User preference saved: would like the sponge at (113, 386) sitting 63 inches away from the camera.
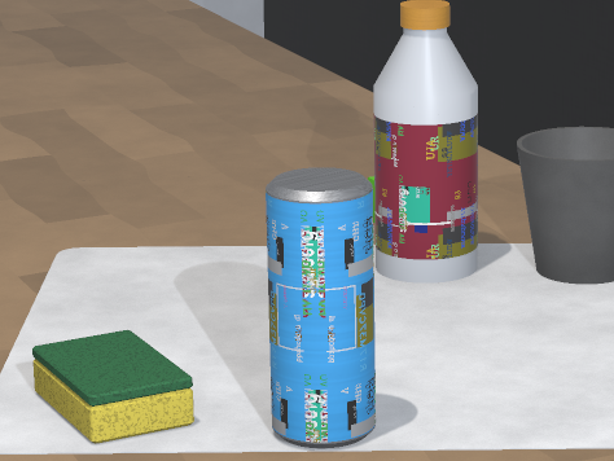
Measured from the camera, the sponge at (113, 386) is 46 inches away.
